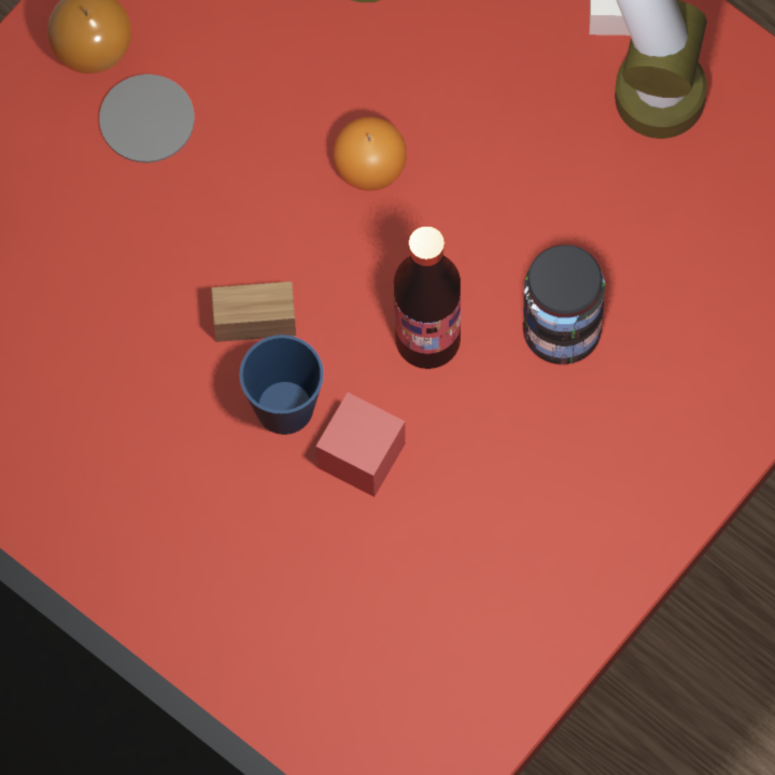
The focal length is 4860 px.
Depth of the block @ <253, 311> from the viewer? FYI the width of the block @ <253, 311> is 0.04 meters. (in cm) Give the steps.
True span ≈ 4.0 cm (your figure)
Opposite edges: (251, 284), (255, 338)
Apparent span = sqrt((255 - 251)^2 + (338 - 284)^2) = 54 px
Distance from the camera = focal length * true span / apparent span = 4860 * 4.0 / 54 = 360.0 cm
